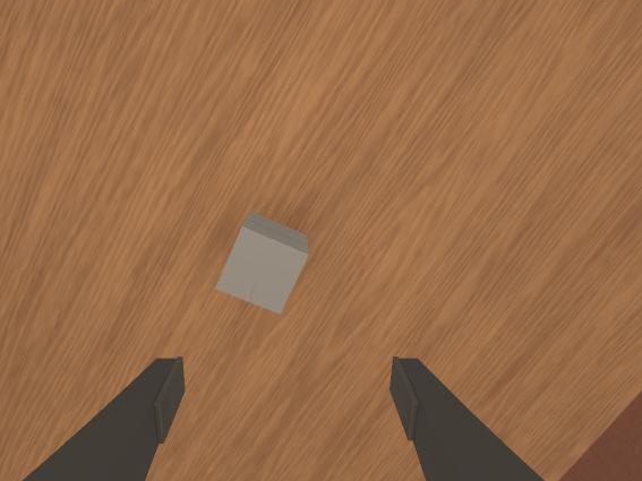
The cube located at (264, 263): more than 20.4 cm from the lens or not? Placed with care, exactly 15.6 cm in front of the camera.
nope
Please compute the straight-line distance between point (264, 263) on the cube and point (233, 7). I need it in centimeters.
11.1 cm
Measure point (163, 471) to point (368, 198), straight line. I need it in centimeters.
20.1 cm
